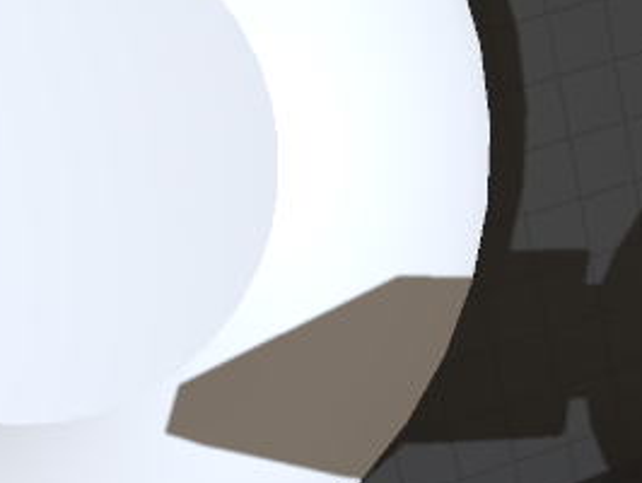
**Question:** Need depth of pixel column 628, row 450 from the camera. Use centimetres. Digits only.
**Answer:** 26

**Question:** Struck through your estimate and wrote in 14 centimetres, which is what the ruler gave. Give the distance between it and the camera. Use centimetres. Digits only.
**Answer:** 14

